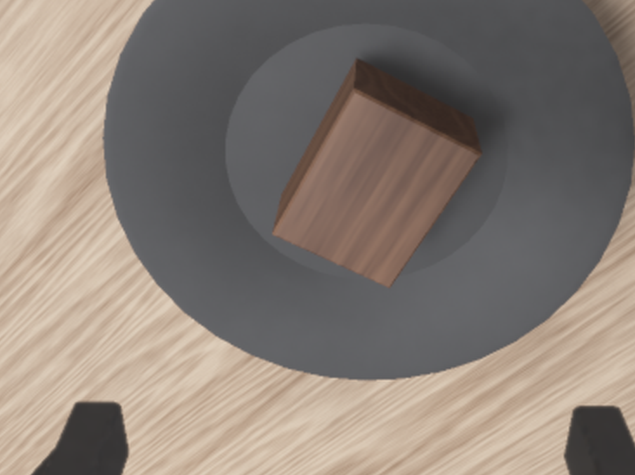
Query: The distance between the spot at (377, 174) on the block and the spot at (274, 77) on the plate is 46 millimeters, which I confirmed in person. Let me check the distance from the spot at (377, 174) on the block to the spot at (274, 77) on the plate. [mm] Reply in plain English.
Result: It comes to 46 millimeters.
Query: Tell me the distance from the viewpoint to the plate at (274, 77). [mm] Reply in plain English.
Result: 238 millimeters.
